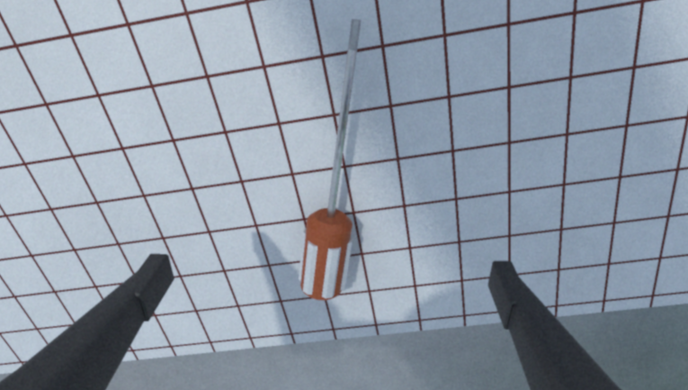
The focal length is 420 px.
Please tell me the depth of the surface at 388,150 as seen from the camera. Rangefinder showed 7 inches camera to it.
7 inches

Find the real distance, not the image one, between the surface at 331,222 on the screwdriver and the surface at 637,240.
5.6 inches

